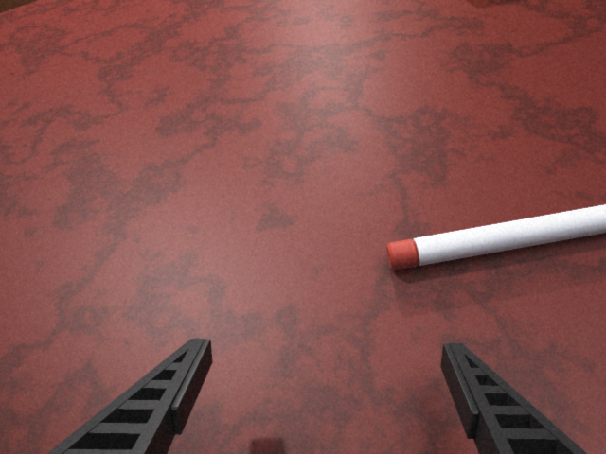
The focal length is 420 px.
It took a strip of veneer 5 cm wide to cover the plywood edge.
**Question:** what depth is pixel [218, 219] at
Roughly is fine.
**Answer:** 19 cm.

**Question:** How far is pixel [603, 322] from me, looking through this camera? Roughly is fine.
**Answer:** 13 cm.

